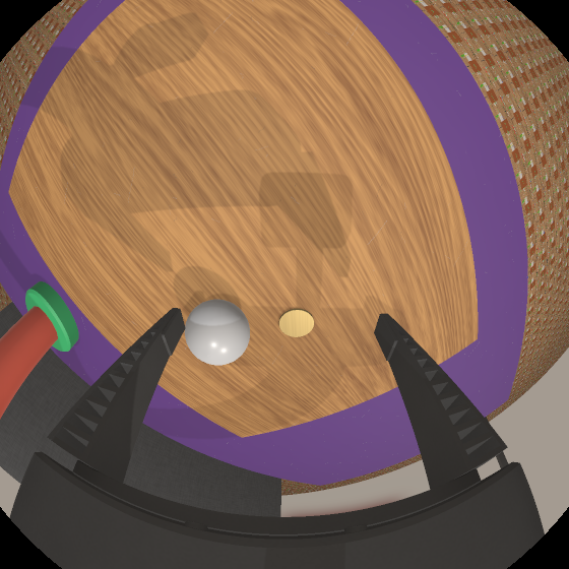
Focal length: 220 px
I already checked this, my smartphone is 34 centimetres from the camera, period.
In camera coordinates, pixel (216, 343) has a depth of 11.8 centimetres.
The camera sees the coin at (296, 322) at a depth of 15.8 centimetres.
